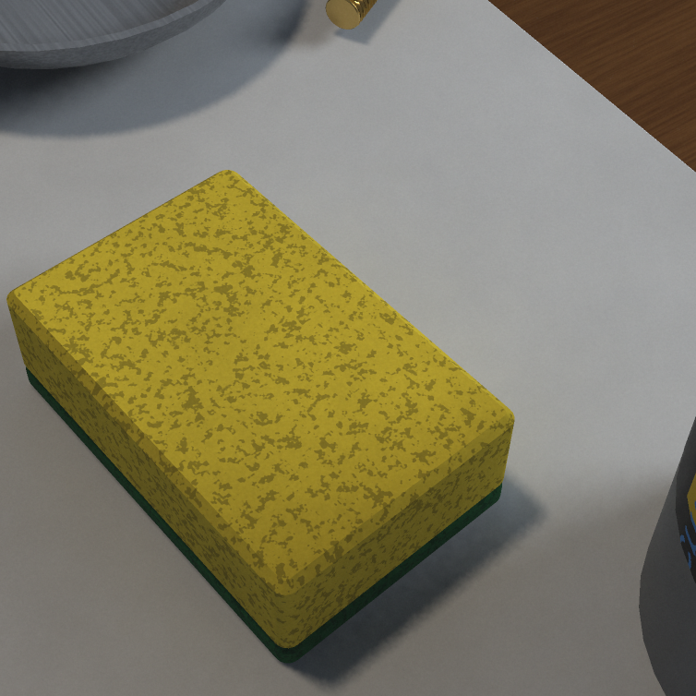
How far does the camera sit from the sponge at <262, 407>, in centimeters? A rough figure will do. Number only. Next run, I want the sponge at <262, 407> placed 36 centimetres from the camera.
28

